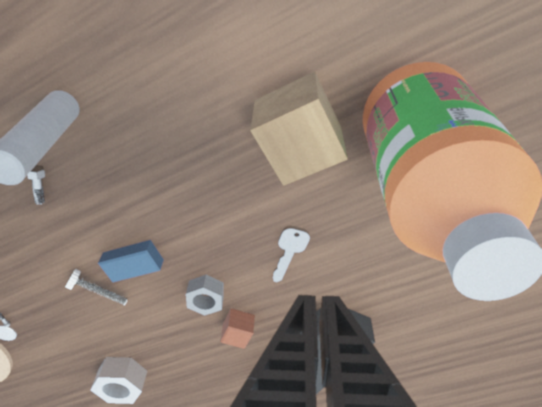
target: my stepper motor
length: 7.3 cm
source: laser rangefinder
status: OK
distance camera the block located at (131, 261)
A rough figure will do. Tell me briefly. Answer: About 31 cm from the camera.
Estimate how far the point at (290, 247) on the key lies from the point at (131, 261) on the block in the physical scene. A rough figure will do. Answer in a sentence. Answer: It's about 11 cm.
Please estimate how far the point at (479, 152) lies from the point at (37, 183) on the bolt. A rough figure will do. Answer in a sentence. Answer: My estimate is 25 cm.
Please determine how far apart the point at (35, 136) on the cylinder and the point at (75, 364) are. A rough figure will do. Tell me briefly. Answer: Straight line: 27 cm.
